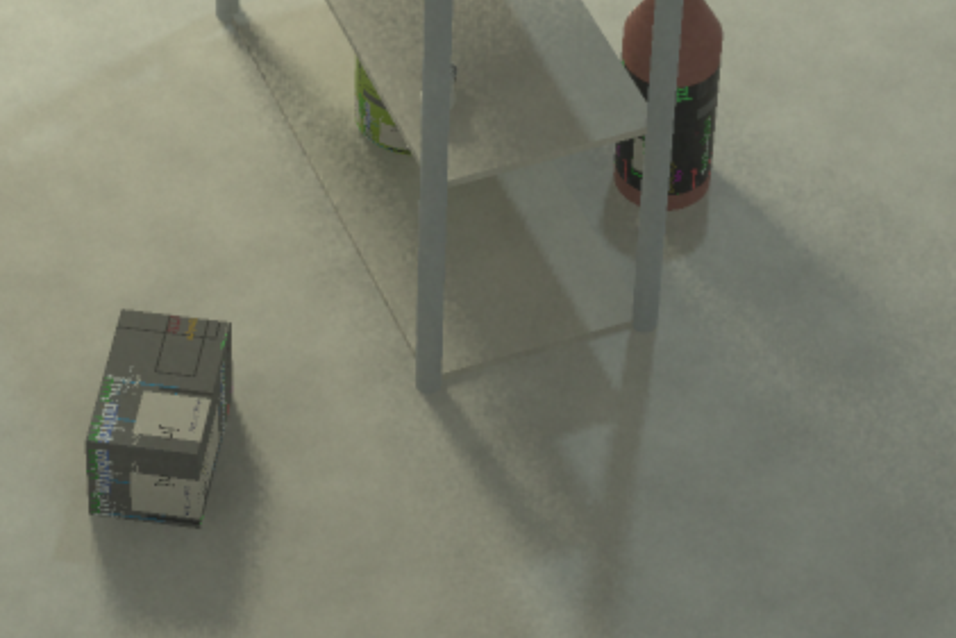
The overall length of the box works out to 0.4 feet.
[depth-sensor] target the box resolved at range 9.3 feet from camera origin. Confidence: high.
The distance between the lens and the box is 9.3 feet.
